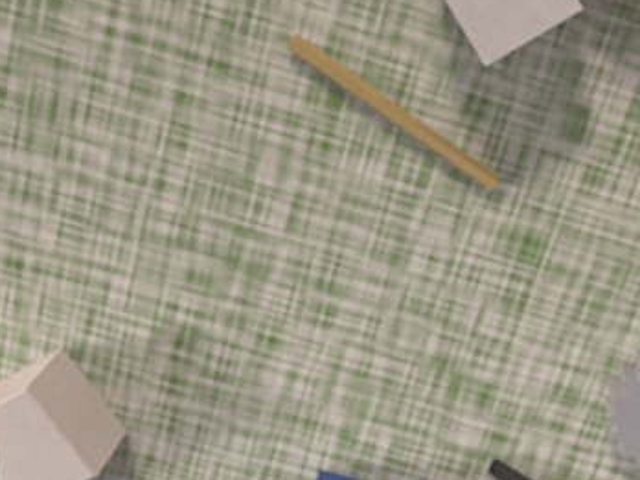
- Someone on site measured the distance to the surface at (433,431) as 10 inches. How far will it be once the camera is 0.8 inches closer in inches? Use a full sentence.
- That comes to 9.2 inches.
